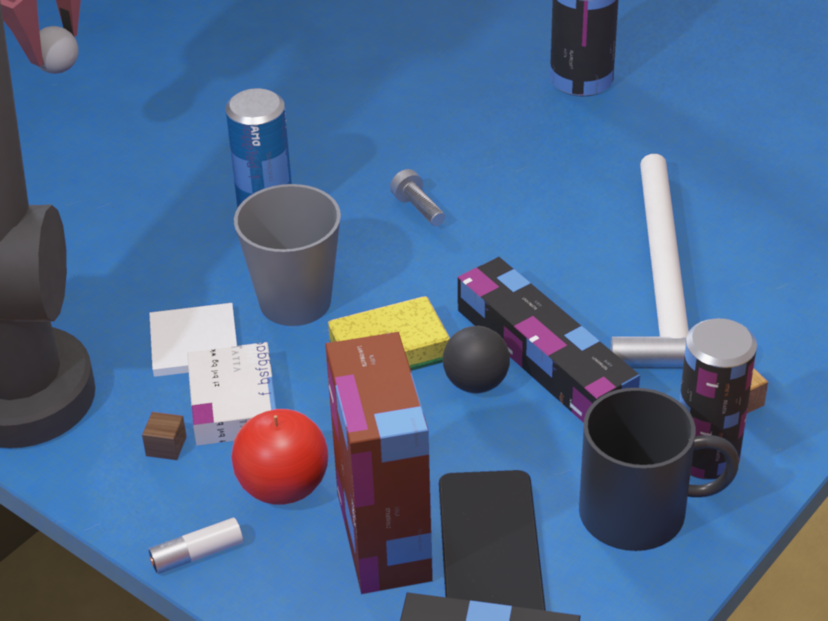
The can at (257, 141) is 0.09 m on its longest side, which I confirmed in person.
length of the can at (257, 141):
0.09 m.
